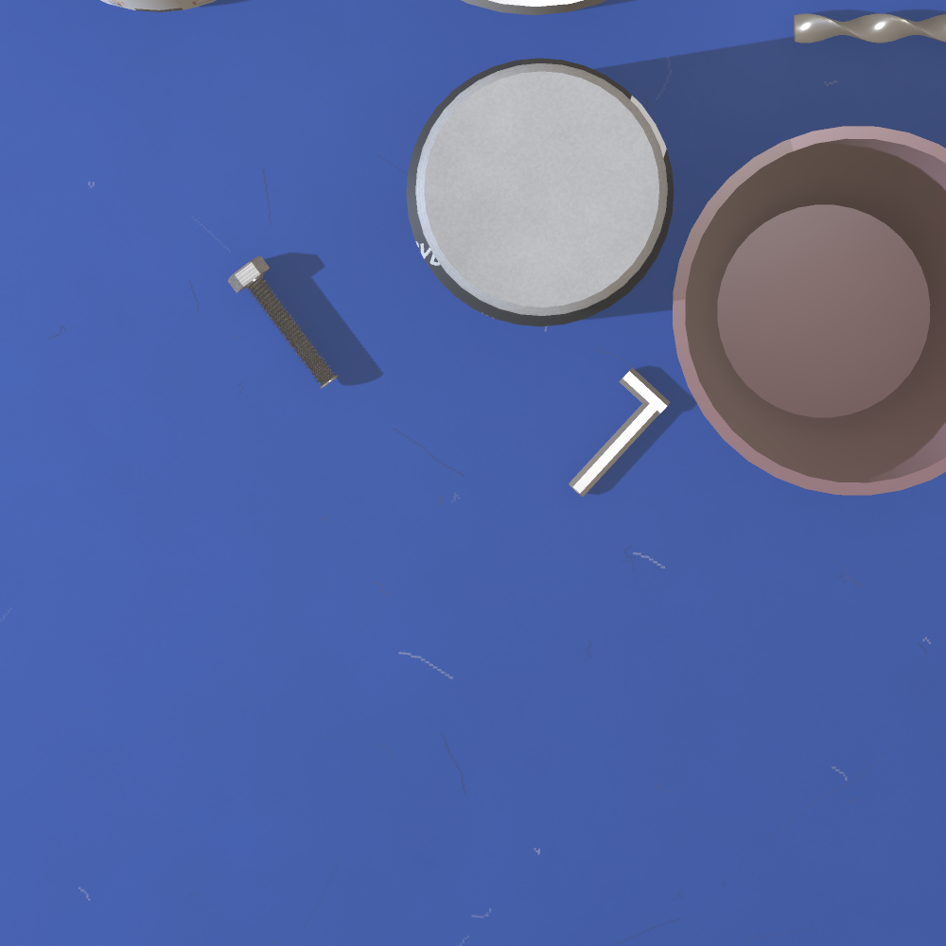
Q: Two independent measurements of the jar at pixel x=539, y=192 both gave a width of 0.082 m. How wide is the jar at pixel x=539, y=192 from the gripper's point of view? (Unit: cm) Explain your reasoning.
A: Actual size = 8.2 cm (given)
There's nothing to calculate: the width is 8.2 cm.
